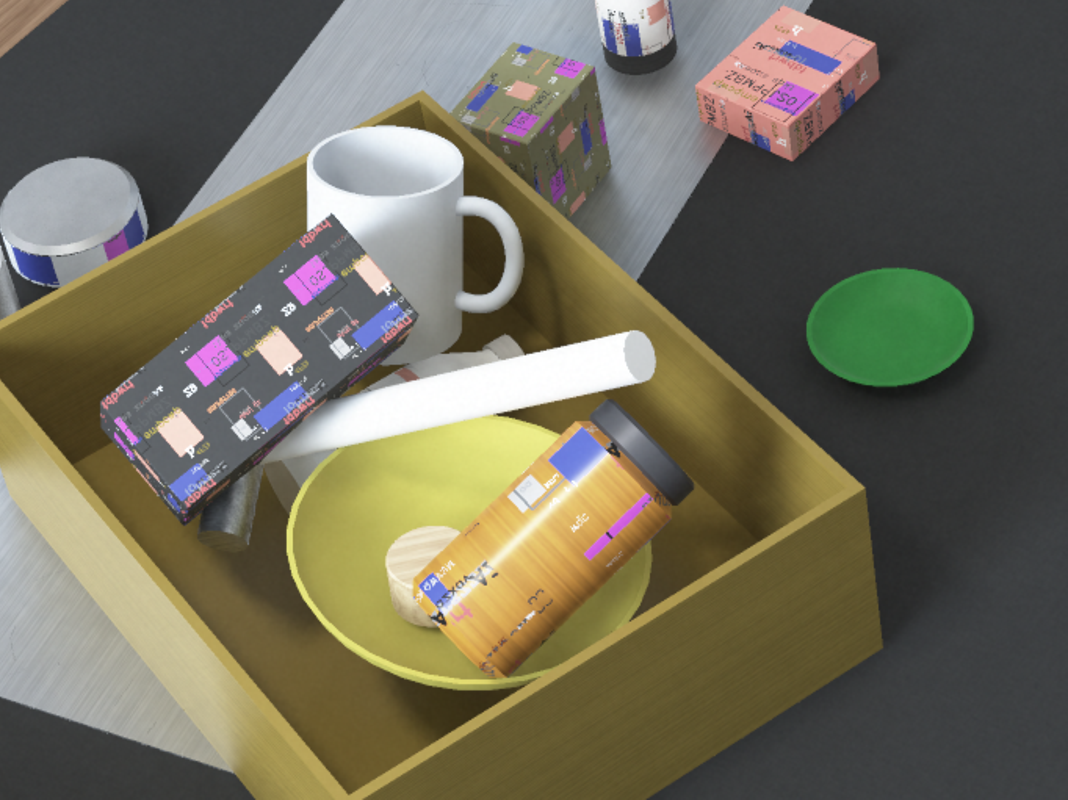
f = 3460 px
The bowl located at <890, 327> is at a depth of 6 ft.
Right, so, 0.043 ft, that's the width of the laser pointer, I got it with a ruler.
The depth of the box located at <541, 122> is 6 ft.
